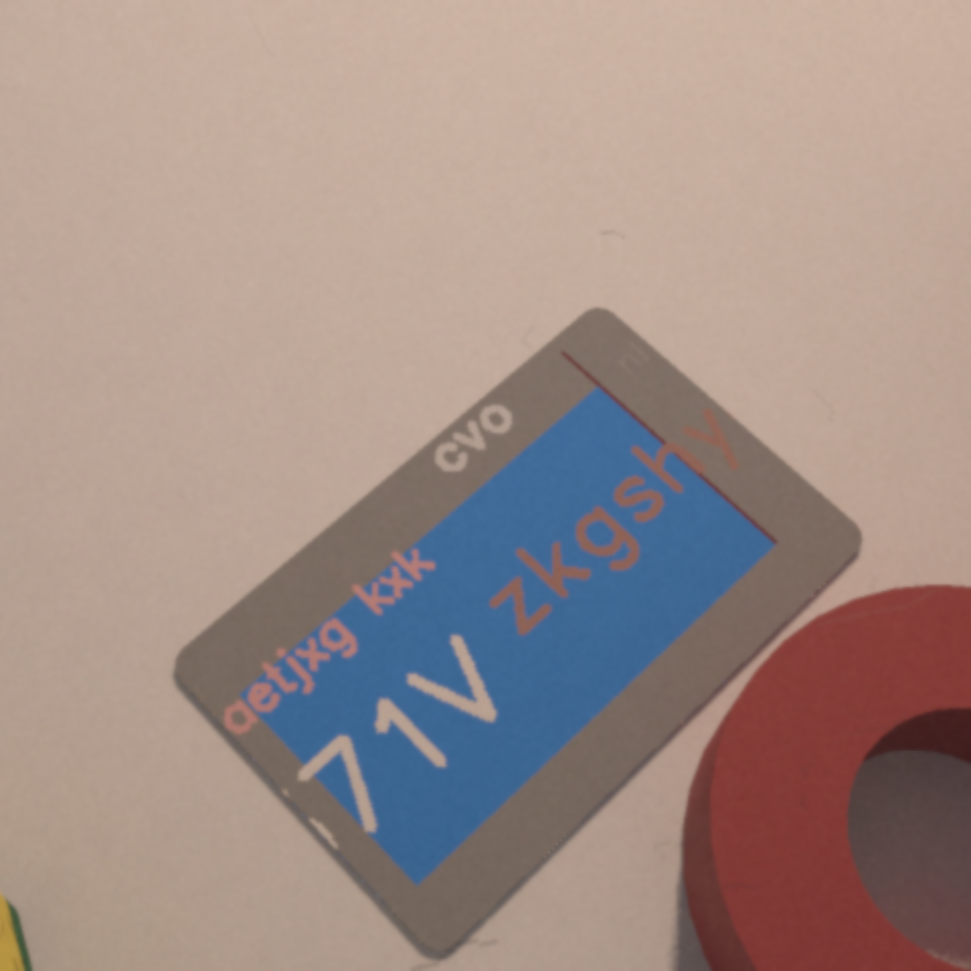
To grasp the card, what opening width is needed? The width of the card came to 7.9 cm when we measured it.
7.9 cm
